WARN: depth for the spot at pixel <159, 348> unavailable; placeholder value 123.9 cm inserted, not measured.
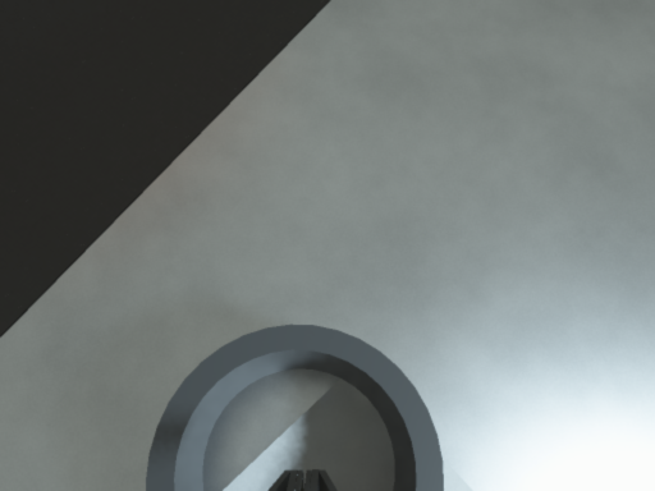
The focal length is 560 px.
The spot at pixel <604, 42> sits 29.6 cm from the camera.
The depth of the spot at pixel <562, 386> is 23.4 cm.
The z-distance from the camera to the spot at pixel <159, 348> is 23.5 cm.
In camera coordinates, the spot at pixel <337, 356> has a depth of 18.8 cm.
